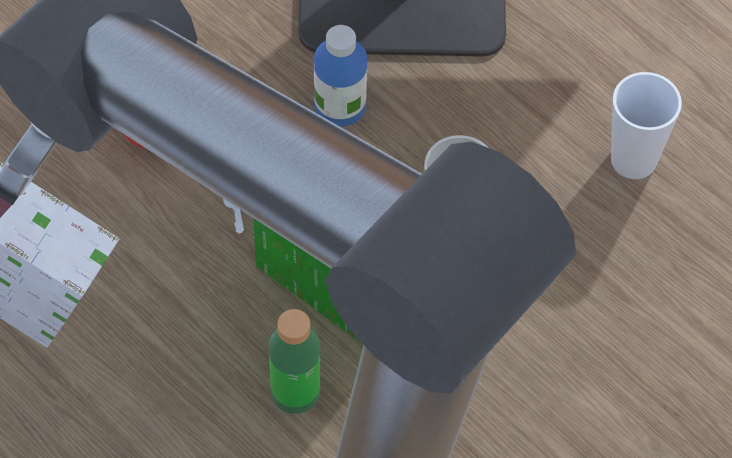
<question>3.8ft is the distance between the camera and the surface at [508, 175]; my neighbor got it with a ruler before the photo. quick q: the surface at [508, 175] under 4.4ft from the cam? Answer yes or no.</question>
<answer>Yes.</answer>
